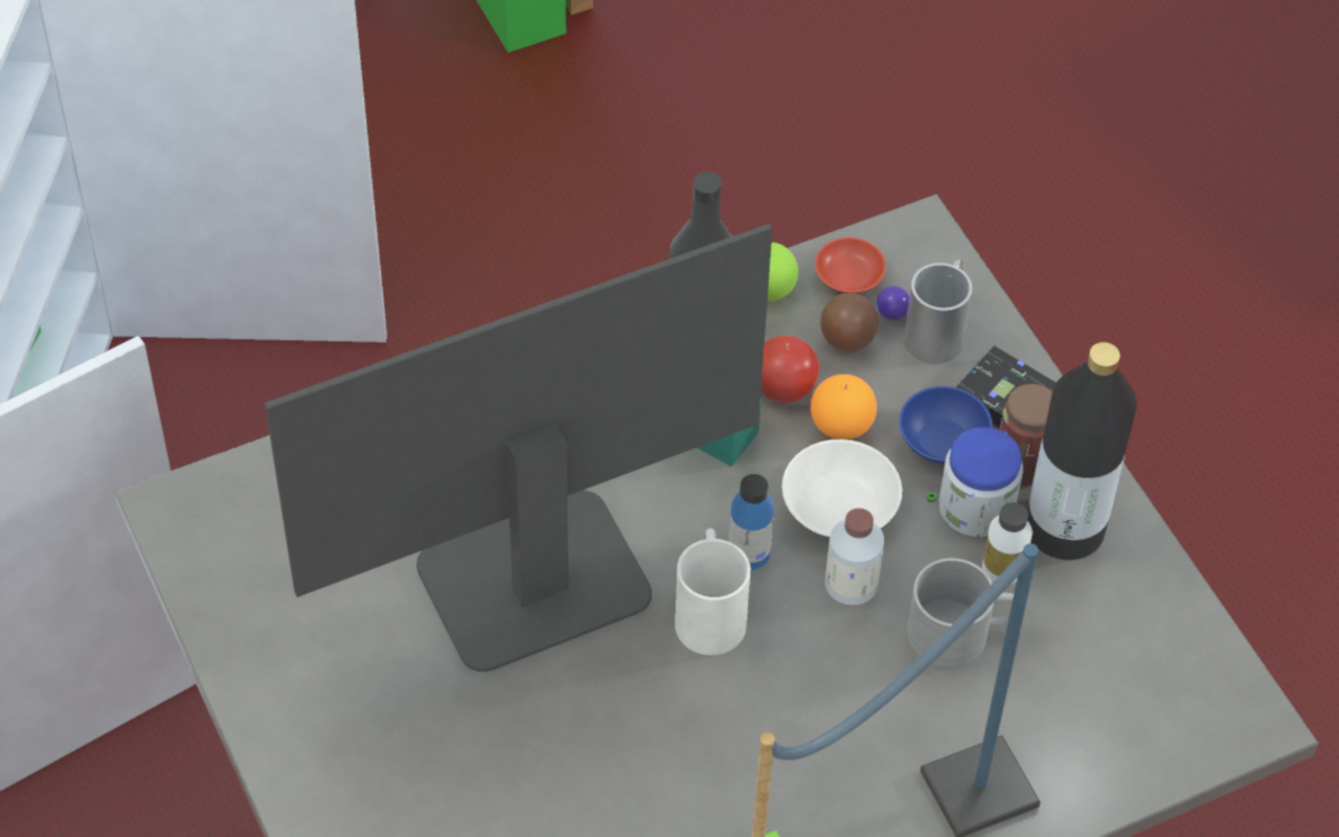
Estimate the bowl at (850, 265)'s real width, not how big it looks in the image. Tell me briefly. Maybe 0.08 m.
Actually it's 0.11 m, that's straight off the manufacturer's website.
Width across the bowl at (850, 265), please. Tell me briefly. 0.11 m wide.
